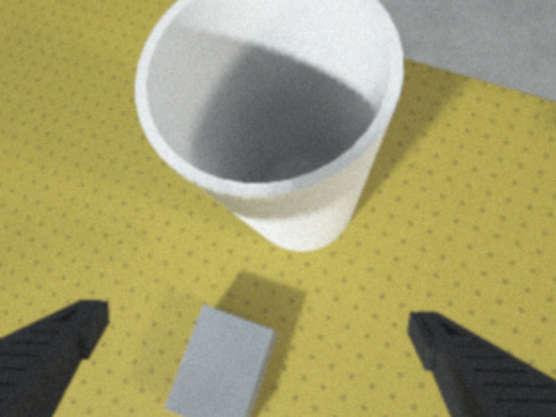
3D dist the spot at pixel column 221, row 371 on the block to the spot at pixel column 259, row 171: 8.8 cm
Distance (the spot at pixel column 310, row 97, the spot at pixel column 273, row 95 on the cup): 1.5 cm
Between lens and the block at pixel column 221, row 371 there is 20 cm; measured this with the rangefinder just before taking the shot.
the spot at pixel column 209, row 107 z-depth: 16.8 cm
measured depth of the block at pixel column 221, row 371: 20 cm
